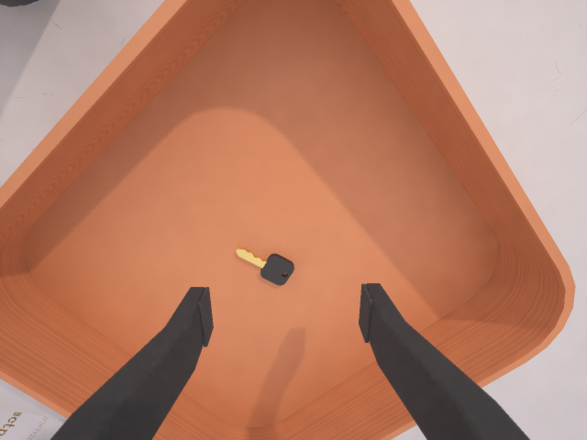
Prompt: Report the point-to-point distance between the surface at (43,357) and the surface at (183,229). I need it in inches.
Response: 4.2 in

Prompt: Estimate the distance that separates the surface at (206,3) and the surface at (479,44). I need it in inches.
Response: 5.4 in

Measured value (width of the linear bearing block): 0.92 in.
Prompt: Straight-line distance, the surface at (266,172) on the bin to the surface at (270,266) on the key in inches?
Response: 2.3 in

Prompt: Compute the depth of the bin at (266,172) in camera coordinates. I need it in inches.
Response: 7.1 in

